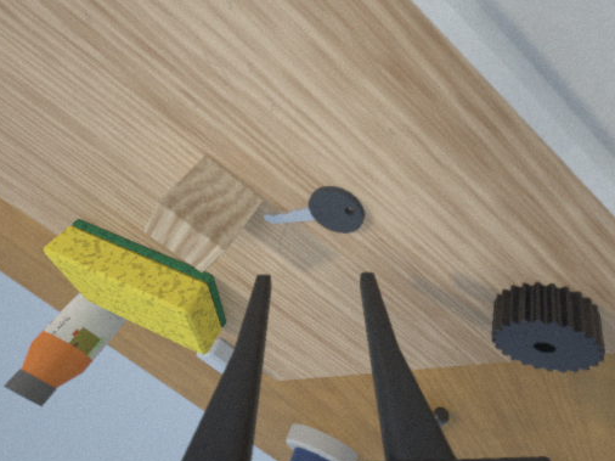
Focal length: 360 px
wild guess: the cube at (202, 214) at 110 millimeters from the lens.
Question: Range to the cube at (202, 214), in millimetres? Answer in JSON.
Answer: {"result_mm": 134}

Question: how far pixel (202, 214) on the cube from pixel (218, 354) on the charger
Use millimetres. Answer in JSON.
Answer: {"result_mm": 208}

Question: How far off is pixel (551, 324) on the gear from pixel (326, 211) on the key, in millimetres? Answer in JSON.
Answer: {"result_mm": 82}

